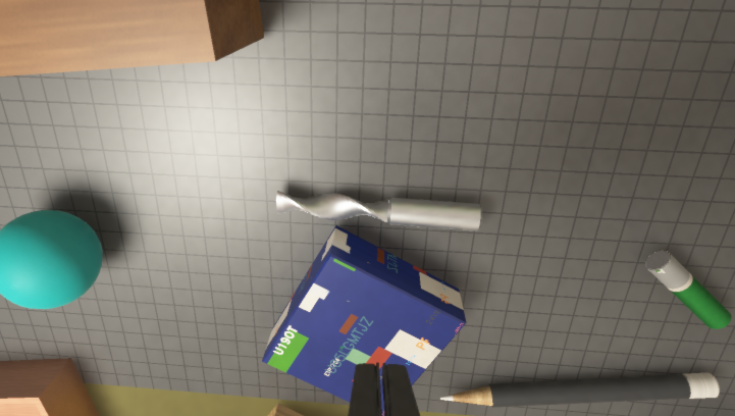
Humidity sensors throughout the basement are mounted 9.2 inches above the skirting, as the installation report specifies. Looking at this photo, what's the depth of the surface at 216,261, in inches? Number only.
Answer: 8.8
